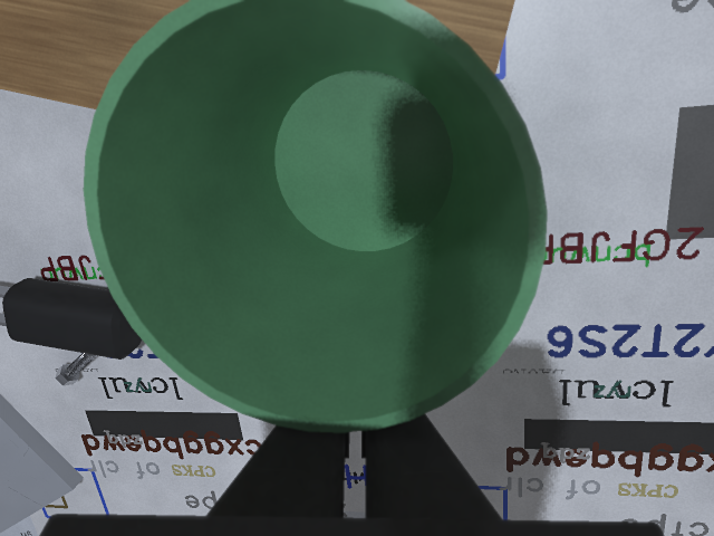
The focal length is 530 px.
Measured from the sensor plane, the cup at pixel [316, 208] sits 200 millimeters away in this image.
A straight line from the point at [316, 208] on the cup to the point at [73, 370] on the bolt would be 145 millimeters long.
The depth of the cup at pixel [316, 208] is 200 millimeters.
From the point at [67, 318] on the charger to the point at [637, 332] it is 227 millimeters.
